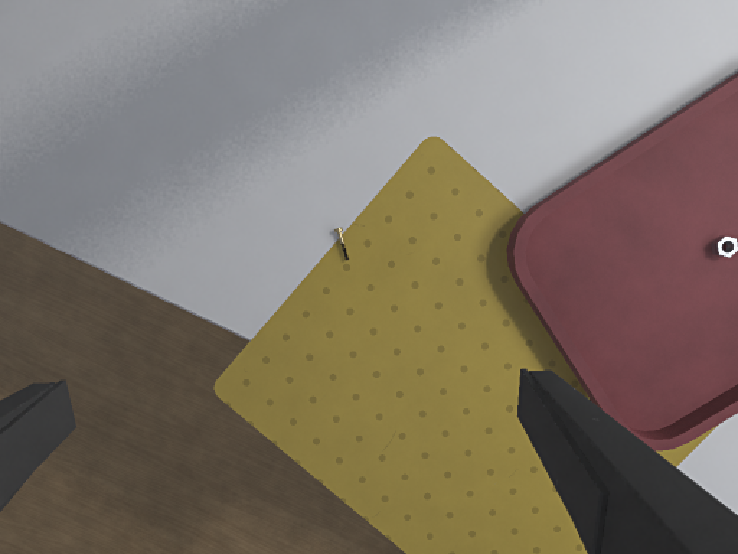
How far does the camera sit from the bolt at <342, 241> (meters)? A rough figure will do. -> 0.35 m
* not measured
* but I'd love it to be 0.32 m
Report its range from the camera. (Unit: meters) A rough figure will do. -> 0.35 m
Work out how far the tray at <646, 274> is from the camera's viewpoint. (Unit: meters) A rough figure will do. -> 0.35 m
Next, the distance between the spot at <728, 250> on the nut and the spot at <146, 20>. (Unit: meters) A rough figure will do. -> 0.43 m
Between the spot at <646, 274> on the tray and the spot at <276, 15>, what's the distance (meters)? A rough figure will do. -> 0.31 m
